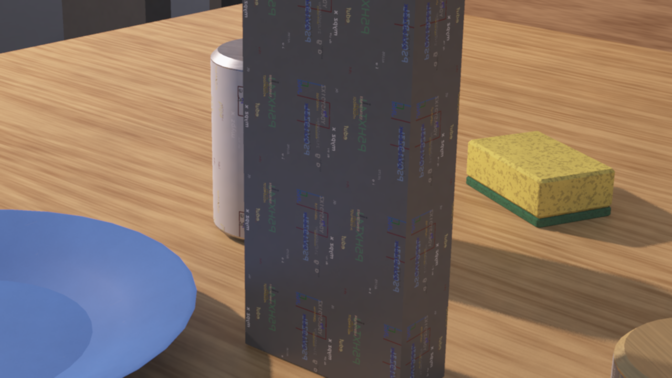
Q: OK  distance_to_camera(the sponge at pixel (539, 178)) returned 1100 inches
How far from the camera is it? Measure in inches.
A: It looks closer to 29.2 inches, so I'd double-check that 1100 inches.
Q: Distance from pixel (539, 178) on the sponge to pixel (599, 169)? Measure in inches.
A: 1.7 inches.
